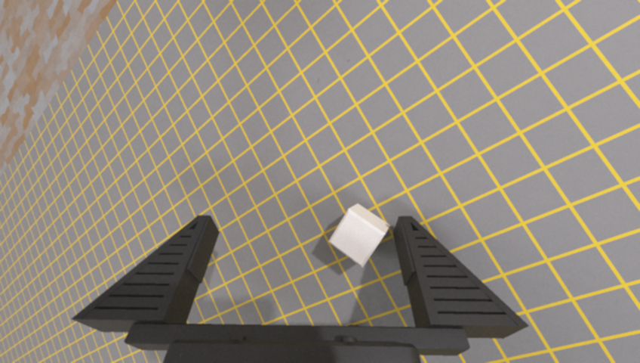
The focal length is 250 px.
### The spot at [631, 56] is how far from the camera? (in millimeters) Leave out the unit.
89

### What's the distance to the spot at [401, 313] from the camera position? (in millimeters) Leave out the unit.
125

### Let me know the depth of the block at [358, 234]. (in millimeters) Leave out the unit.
111

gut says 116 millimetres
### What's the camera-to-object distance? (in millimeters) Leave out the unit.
111

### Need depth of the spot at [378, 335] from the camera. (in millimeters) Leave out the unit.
80

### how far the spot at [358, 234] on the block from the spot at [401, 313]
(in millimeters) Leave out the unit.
51

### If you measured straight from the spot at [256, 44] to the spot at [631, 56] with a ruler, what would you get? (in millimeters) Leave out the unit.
165

